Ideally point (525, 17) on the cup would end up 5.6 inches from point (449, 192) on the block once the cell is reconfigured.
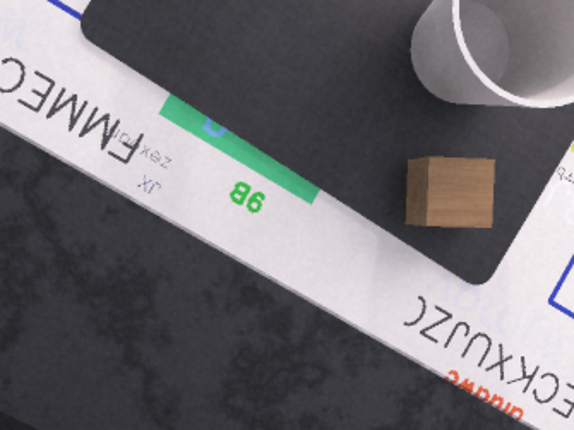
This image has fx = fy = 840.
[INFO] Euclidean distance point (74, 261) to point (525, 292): 29.3 inches
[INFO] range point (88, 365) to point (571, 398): 29.8 inches
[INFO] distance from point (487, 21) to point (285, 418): 31.2 inches
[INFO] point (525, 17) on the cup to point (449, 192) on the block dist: 4.3 inches
